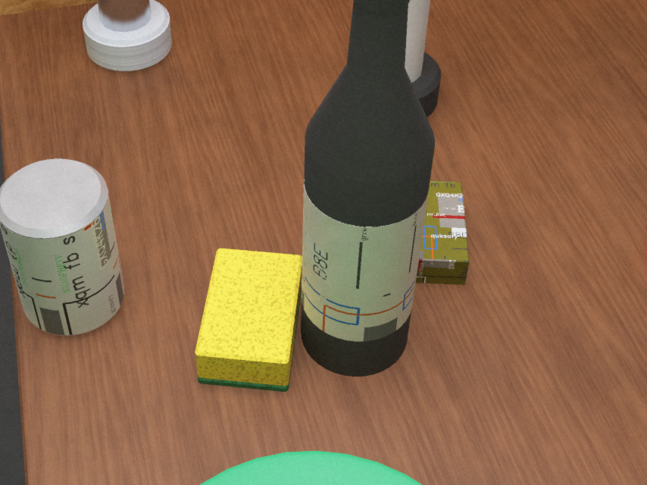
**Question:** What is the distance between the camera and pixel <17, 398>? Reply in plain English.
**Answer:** 162.2 centimeters or so.

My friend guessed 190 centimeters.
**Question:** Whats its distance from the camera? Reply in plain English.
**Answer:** The camera is 162.2 centimeters from pixel <17, 398>.

